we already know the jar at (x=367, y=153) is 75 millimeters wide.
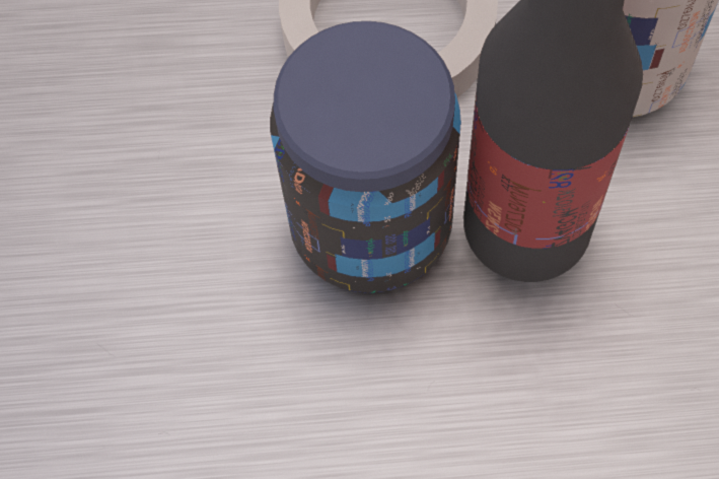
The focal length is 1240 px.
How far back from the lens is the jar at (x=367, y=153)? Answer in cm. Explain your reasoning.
Actual span ≈ 7.5 cm (given)
Edge pixels: (279, 174), (459, 137)
Span in the image = sqrt((459 - 279)^2 + (174 - 137)^2) = 184 px
Depth = focal length * actual span / span in the image = 1240 * 7.5 / 184 = 50.5 cm
